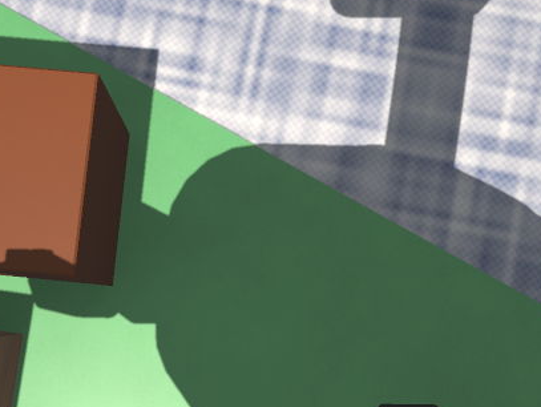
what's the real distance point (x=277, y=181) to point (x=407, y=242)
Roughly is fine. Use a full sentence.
The 3D distance between point (x=277, y=181) and point (x=407, y=242) comes to 0.04 m.
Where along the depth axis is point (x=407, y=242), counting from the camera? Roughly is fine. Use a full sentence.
Point (x=407, y=242) sits 0.22 m from the camera.
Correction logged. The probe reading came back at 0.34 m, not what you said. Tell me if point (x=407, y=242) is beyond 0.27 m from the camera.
Yes
